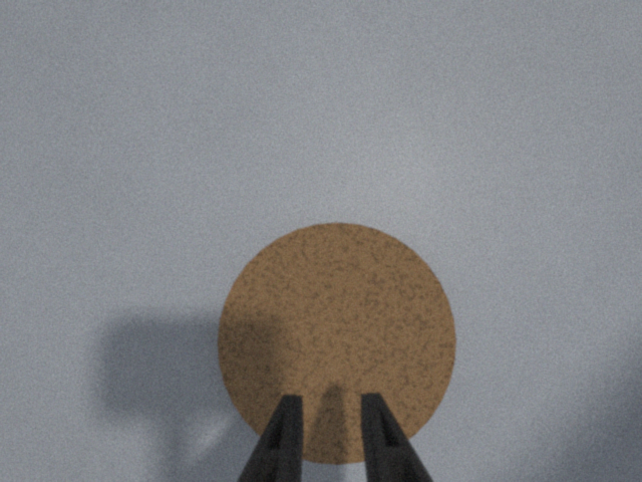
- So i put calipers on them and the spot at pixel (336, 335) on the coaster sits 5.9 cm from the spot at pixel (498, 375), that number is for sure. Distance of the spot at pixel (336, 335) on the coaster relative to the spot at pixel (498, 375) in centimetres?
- 5.9 centimetres
